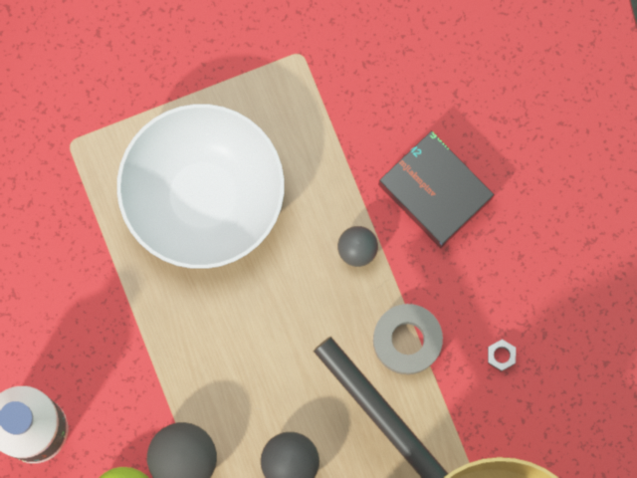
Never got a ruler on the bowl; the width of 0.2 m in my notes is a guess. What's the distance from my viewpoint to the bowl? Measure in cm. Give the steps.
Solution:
Real span ≈ 15.8 cm
Edge pixels: (117, 186), (283, 186)
Span in pixels = 283 - 117 = 166 px
Focal length ≈ 2230 px
Distance from the camera = focal length · real span / span in pixels = 2230 · 15.8 / 166 = 212.3 cm
